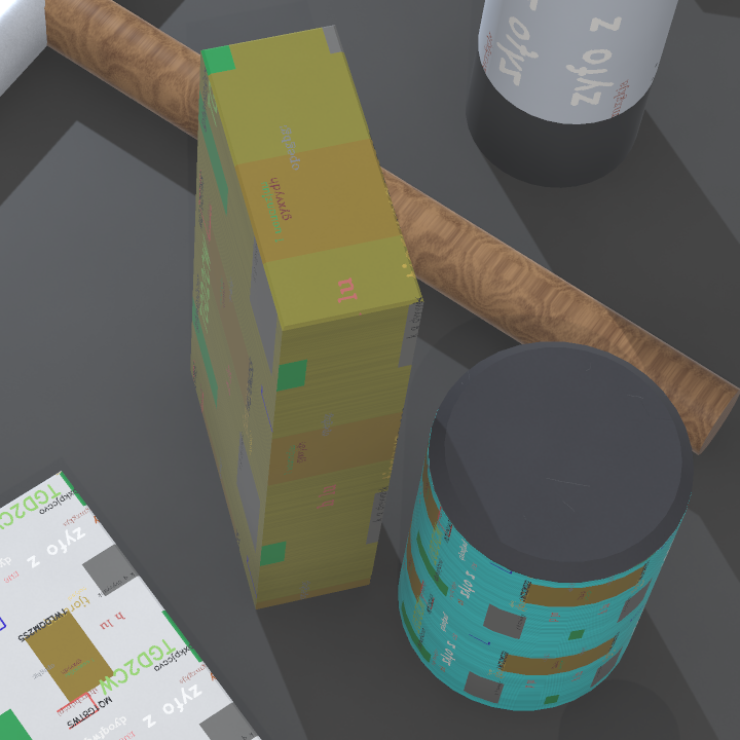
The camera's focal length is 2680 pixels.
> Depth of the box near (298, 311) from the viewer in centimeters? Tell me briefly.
The box near (298, 311) sits 67.2 centimetres from the camera.
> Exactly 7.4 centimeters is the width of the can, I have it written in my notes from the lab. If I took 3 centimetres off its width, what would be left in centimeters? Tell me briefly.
That would be 4.4 centimetres.
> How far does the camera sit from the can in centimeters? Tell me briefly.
The range from the camera to the can is 75.9 centimetres.
